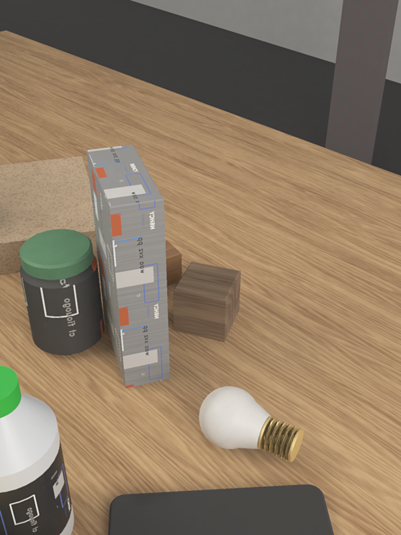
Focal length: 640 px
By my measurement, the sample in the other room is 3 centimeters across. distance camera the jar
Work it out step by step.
Actual size ≈ 6.4 cm
Edges: (24, 296), (99, 288)
Size in the image = √((99 − 24)² + (296 − 288)²) = 75 px
Depth = focal length × actual size ÷ size in the image = 640 × 6.4 ÷ 75 = 54.6 cm
